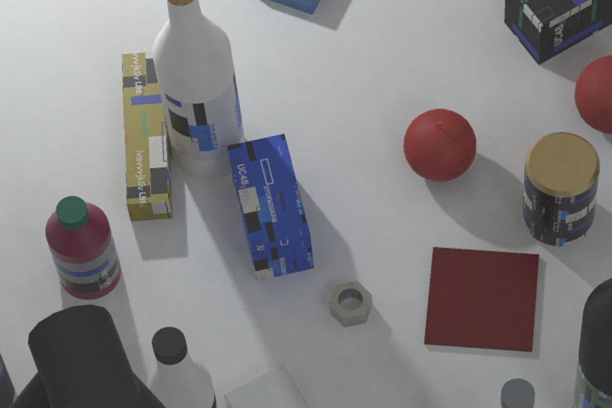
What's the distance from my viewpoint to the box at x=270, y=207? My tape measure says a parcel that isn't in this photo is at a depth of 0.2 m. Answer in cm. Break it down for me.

Actual size ≈ 6.1 cm
Edges: (241, 214), (301, 199)
Apparent size = √((301 - 241)² + (214 - 199)²) = 62 px
Focal length ≈ 2340 px
Depth = focal length · actual size / apparent size = 2340 · 6.1 / 62 = 230.2 cm
